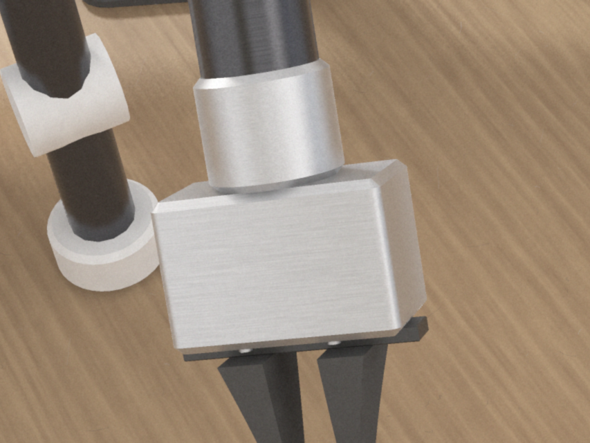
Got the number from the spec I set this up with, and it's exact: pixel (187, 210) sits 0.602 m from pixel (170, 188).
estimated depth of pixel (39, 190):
1.306 m
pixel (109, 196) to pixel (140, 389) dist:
0.121 m
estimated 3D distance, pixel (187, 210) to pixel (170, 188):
0.602 m
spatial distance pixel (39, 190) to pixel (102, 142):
0.155 m
